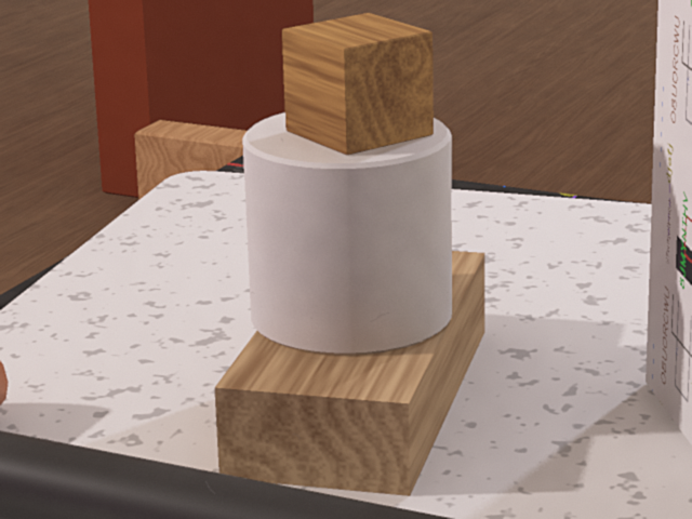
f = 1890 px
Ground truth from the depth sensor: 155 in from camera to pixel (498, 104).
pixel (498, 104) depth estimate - 155 in
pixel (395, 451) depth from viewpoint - 25 in
